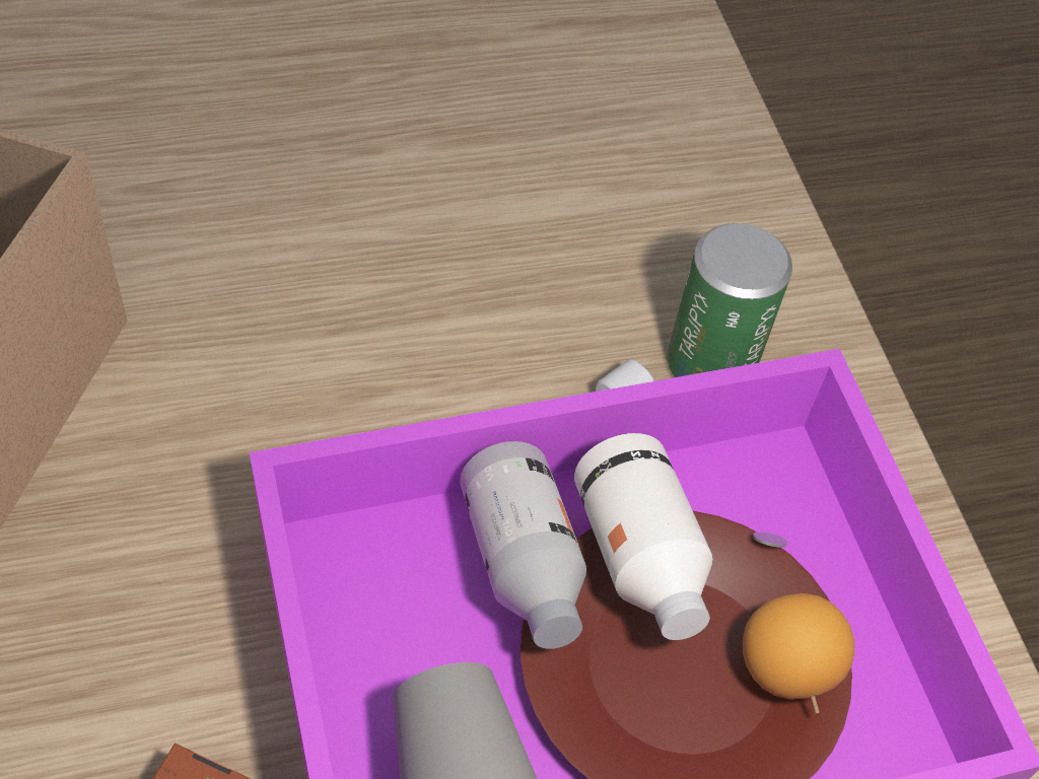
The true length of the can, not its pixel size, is 4.1 inches.
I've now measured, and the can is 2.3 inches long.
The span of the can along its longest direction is 2.3 inches.
